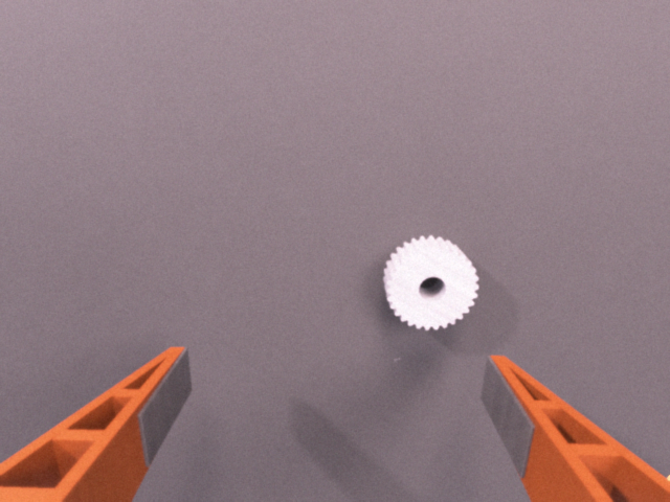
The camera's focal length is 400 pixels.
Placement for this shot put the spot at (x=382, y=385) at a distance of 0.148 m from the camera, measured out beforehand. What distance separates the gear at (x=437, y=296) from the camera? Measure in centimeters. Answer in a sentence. The camera depth at the gear at (x=437, y=296) is 12.7 centimeters.
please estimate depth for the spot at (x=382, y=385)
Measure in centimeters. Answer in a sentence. The camera depth at the spot at (x=382, y=385) is 14.8 centimeters.
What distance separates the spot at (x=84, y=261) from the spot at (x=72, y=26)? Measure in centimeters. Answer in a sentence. Measured point to point, the spot at (x=84, y=261) and the spot at (x=72, y=26) are 7.1 centimeters apart.
